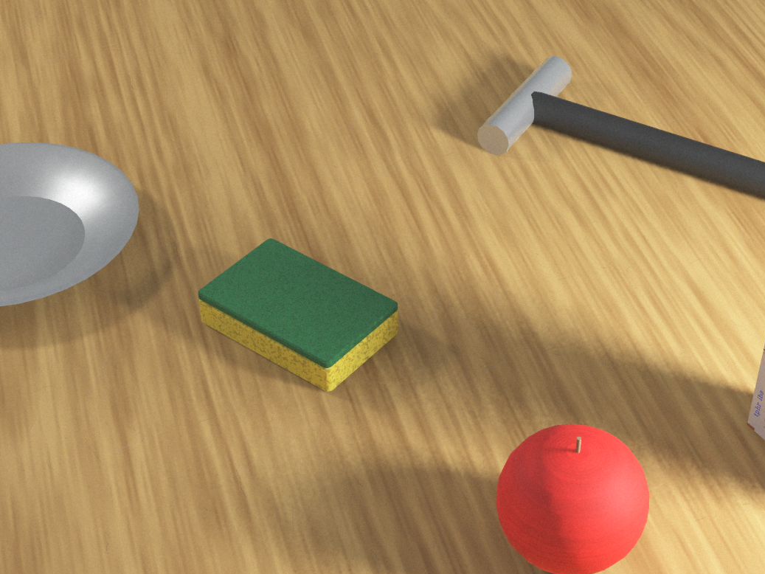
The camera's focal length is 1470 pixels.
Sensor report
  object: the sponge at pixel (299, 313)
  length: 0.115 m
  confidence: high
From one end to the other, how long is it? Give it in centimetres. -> 11.5 centimetres
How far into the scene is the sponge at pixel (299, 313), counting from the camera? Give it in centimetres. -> ~93.7 centimetres
